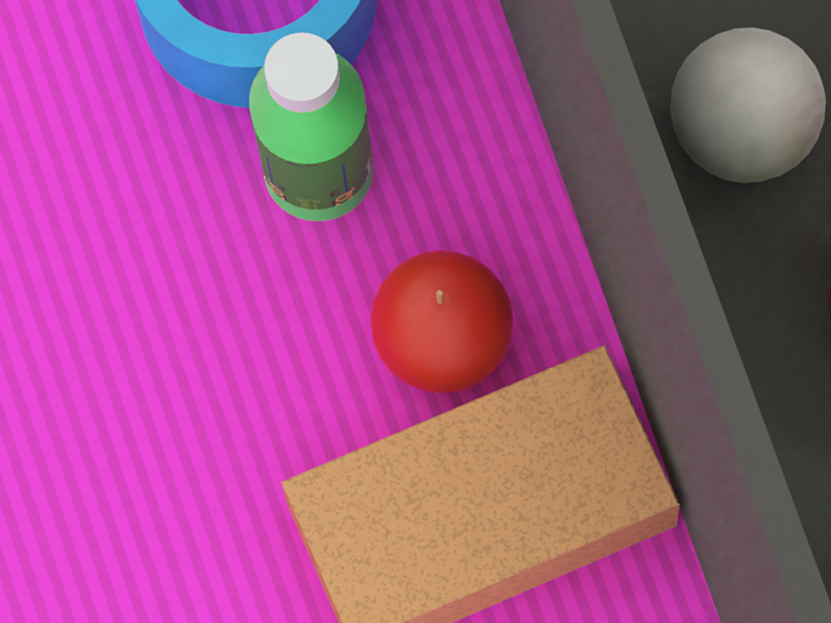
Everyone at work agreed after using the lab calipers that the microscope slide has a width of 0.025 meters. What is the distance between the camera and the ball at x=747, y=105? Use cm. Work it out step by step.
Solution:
Actual span ≈ 6.6 cm
Opposite edges: (673, 127), (821, 83)
Span in pixels = √((821 − 673)² + (127 − 83)²) = 154 px
Focal length ≈ 3700 px
Depth = focal length × actual span ÷ span in pixels = 3700 × 6.6 ÷ 154 = 158.6 cm
